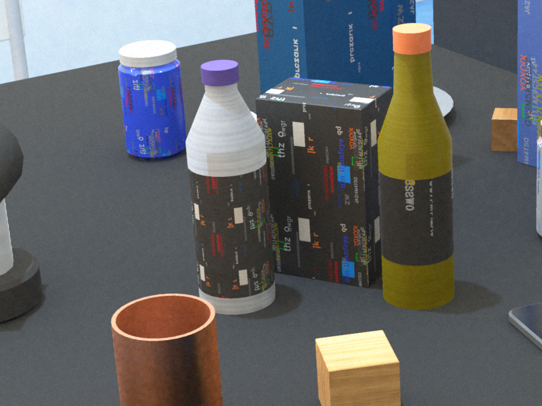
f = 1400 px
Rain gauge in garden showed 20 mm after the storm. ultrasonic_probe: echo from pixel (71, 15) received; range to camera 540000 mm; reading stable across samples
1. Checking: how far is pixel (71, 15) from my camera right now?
540000 mm can't be right. It looks like about 4516 mm.
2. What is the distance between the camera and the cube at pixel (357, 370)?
970 mm
